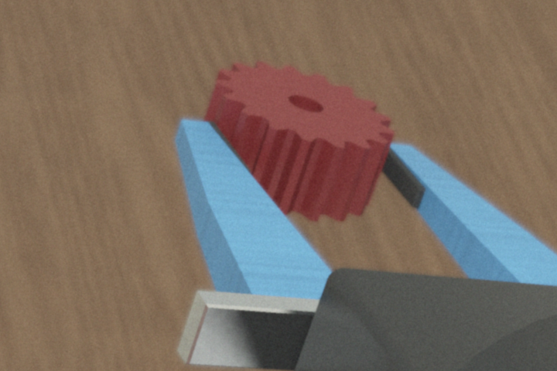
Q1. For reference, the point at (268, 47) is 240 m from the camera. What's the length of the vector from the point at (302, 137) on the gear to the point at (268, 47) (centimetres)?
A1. My estimate is 190.3cm.

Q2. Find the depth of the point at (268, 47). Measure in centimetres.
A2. That 240 m doesn't fit this picture. I'd estimate 243.3cm.

